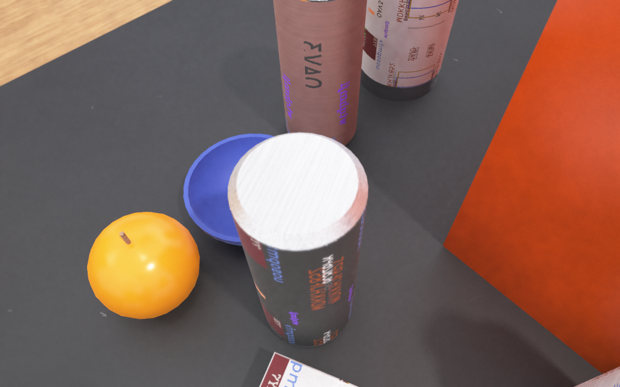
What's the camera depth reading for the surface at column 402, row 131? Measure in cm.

Roughly 35.9 cm

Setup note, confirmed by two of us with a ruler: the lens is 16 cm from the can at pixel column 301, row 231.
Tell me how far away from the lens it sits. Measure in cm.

16 cm

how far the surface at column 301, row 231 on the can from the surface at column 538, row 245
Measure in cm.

Roughly 13.7 cm

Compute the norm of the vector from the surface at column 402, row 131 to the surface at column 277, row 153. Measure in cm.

Roughly 19.5 cm

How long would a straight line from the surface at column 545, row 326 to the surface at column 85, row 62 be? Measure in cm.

Roughly 40.1 cm

